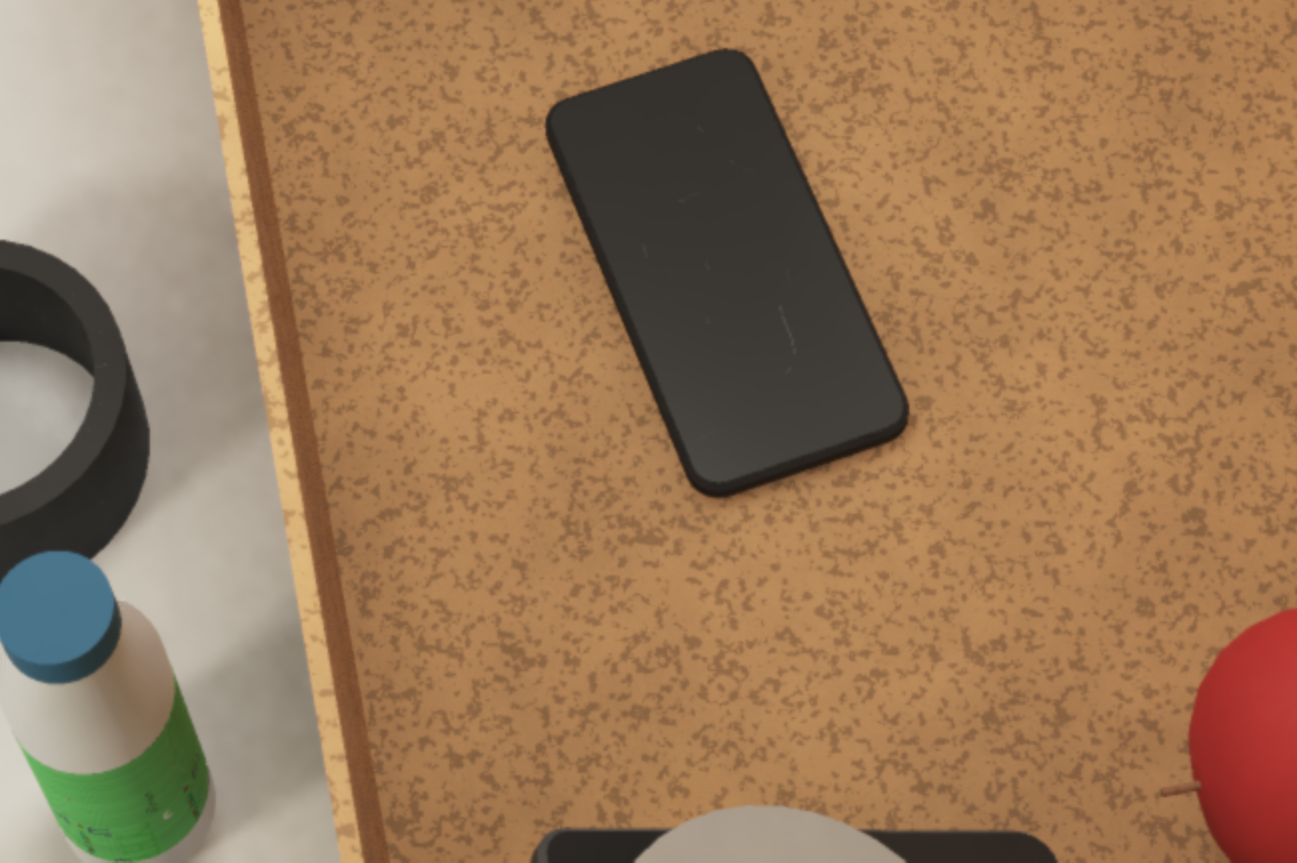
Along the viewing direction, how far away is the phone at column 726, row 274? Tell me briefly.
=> Its depth is about 100.6 cm.
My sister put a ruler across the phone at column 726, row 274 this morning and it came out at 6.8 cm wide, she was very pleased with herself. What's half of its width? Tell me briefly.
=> That would be 3.4 cm.
